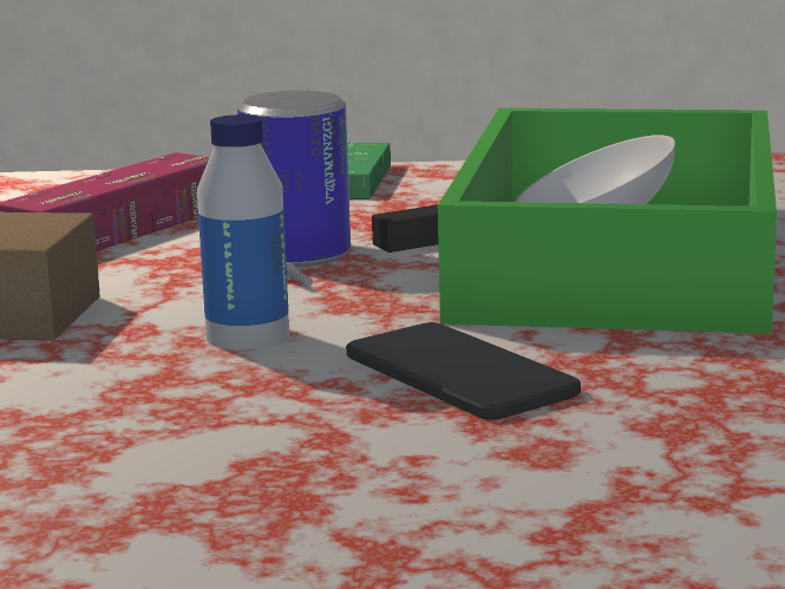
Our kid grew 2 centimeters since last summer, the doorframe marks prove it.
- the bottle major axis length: 14 centimeters.
